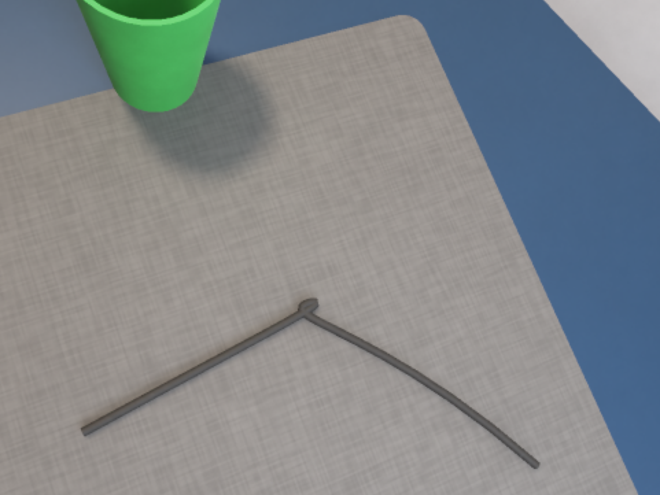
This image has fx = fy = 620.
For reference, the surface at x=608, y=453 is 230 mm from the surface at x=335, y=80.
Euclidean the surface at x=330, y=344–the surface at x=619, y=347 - 152 mm.
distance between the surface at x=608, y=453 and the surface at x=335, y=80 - 230 mm.
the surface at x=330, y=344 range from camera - 288 mm.
